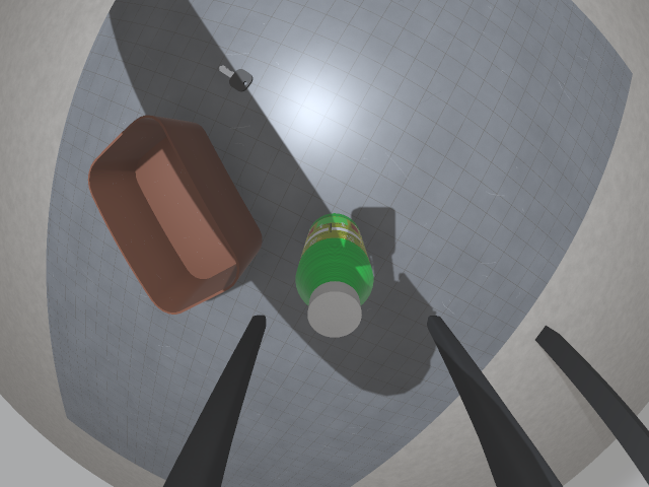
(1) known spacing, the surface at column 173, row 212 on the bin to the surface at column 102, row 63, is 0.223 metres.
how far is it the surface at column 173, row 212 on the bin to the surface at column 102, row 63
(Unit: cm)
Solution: 22.3
